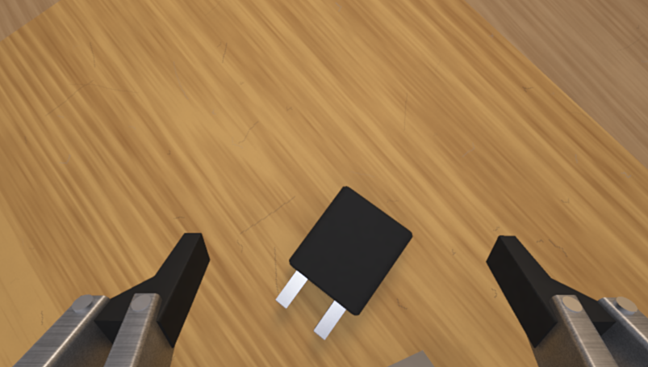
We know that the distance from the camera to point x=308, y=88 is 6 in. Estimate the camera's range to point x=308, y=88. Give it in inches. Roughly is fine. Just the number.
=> 6
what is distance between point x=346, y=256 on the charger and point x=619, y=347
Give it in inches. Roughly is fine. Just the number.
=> 3
